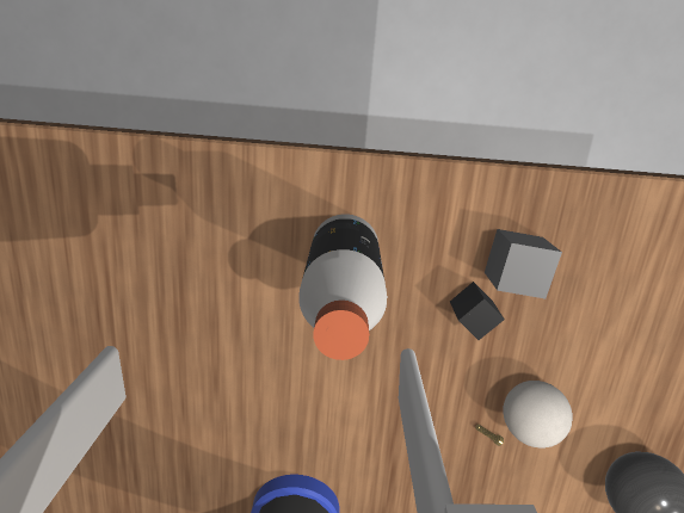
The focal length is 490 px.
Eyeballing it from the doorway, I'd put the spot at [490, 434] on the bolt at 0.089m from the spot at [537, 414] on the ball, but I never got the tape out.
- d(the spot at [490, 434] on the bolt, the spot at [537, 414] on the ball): 0.075m.
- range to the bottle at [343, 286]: 0.278m.
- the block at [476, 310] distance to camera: 0.384m.
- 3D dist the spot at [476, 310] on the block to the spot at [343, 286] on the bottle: 0.152m.
